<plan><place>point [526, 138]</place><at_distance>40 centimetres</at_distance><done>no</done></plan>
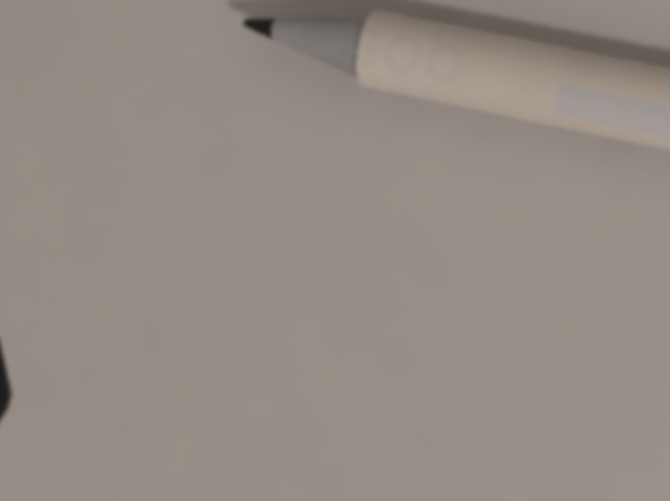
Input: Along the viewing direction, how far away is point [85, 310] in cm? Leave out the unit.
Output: 27
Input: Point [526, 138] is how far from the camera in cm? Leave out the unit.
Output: 24
